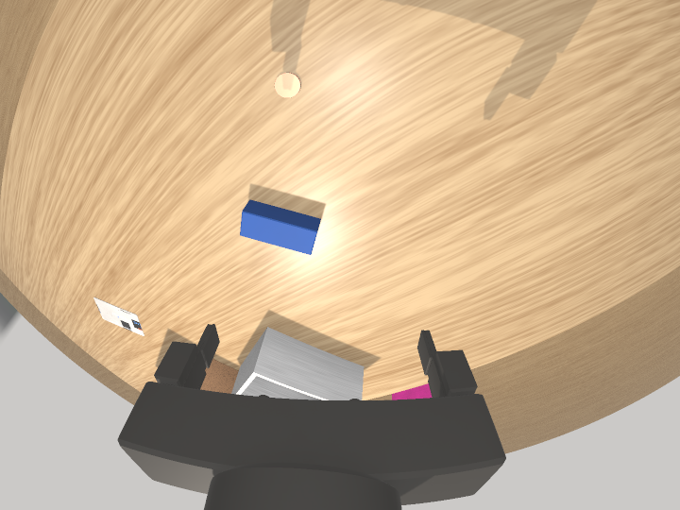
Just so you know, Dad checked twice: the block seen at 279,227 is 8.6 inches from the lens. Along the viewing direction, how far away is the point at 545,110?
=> 6.3 inches
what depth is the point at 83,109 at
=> 7.1 inches
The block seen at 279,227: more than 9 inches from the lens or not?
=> nope
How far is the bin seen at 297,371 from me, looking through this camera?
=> 11.9 inches
